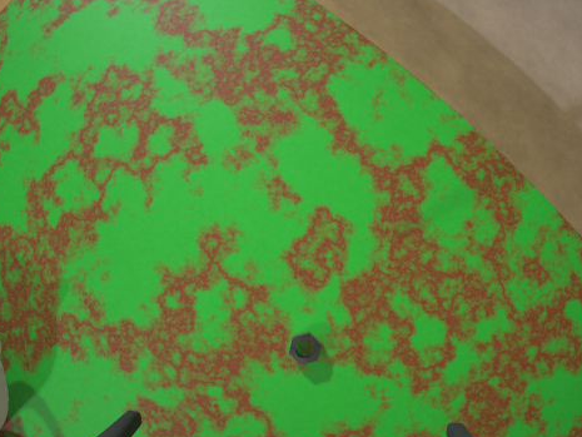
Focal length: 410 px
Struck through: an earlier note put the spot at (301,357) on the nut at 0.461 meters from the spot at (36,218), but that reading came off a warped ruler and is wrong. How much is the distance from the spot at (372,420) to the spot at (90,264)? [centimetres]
19.6
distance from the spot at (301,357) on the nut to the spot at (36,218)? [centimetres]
19.8
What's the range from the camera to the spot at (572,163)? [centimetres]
38.4
